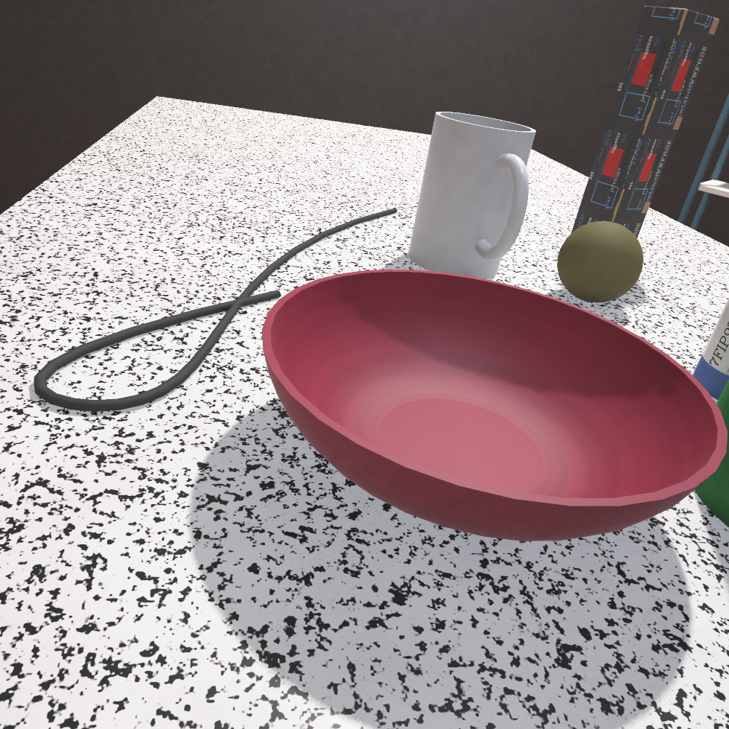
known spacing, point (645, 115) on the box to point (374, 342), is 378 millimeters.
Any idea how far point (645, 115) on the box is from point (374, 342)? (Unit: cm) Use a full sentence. The Euclidean distance from point (645, 115) on the box to point (374, 342) measures 37.8 centimeters.
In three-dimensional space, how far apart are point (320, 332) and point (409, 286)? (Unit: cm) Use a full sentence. A straight line from point (320, 332) to point (409, 286) would be 6.4 centimeters long.
